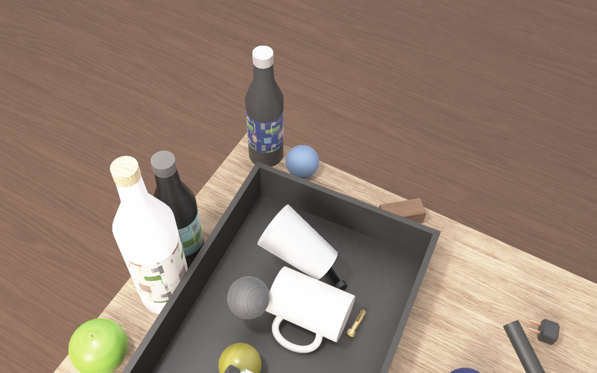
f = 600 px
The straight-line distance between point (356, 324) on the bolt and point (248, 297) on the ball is 174 mm.
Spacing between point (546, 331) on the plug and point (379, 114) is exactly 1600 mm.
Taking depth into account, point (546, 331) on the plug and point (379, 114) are 1600 mm apart.
